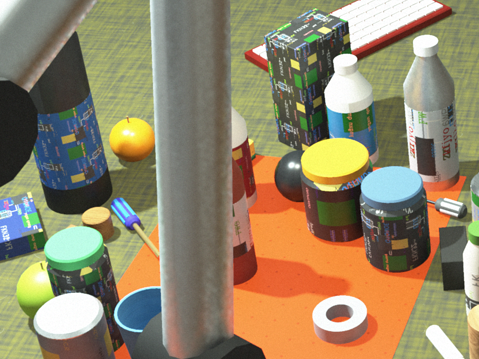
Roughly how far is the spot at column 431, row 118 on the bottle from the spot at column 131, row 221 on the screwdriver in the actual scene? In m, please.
about 0.4 m
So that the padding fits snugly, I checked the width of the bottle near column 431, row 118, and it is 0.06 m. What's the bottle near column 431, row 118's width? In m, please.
0.06 m
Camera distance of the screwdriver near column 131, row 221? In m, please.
about 1.76 m
